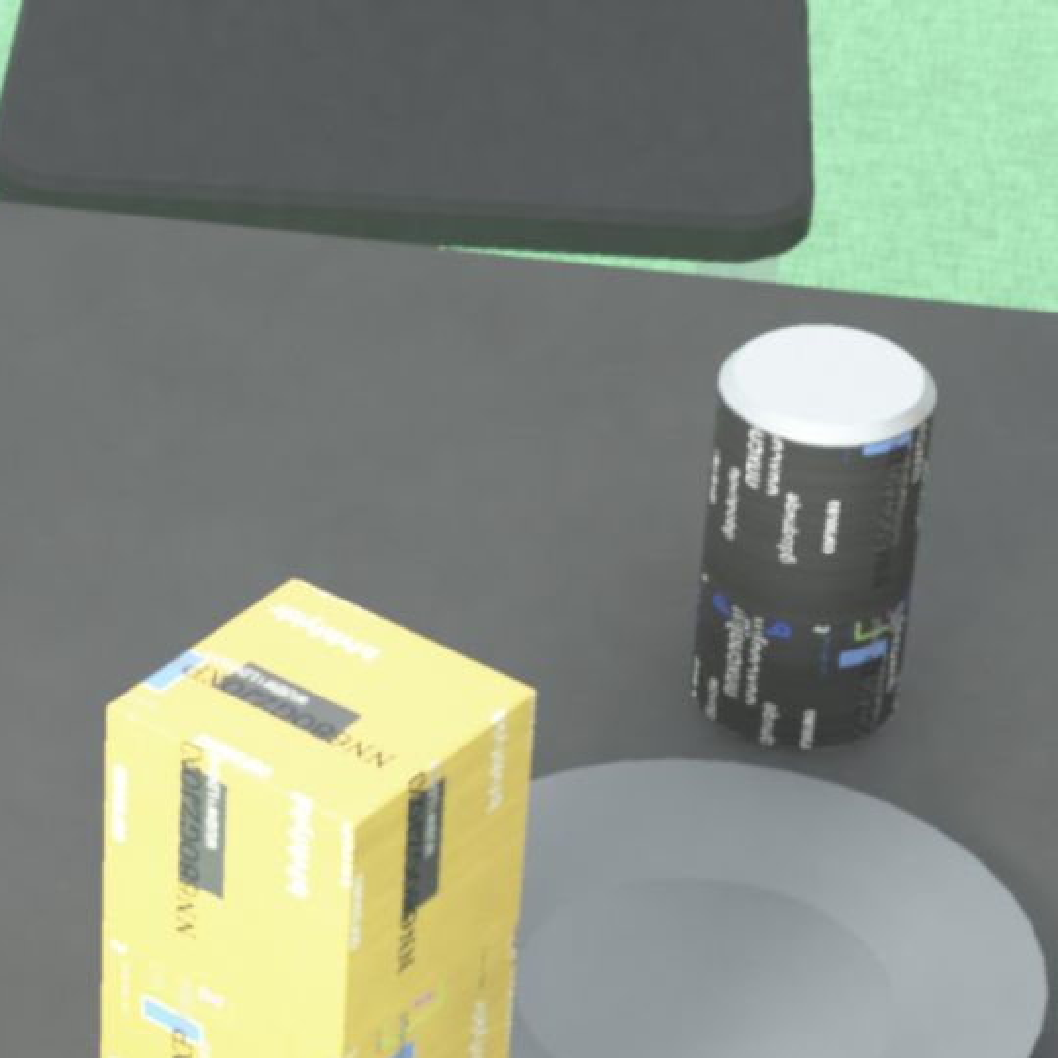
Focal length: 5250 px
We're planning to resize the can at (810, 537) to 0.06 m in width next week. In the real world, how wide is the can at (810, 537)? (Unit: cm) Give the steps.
Depth ~ 162.4 cm
Opposite edges: (706, 527), (915, 550)
Span in pixels = sqrt((915 - 706)**2 + (550 - 527)**2) = 210 px
Actual span = depth * span in pixels / focal length = 162.4 * 210 / 5250 = 6.5 cm
